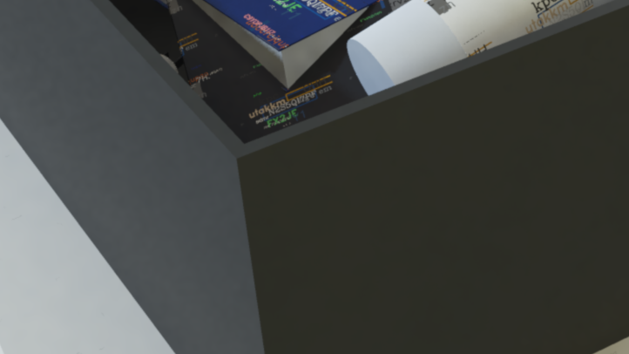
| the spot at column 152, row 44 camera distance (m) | 1.238 |
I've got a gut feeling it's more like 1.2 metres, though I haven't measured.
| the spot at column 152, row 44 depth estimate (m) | 1.238 |
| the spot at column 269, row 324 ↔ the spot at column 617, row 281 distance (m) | 0.219 |
